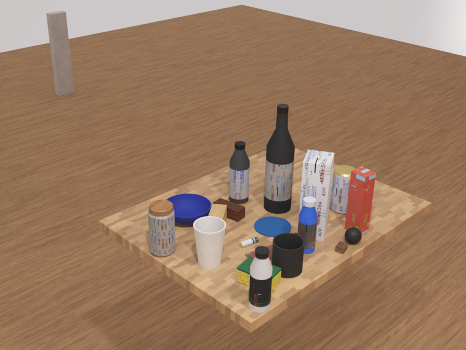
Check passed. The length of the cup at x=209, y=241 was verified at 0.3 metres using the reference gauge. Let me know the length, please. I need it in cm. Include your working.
Actual size ≈ 30.0 cm (as stated)
Answer: 30.0 cm
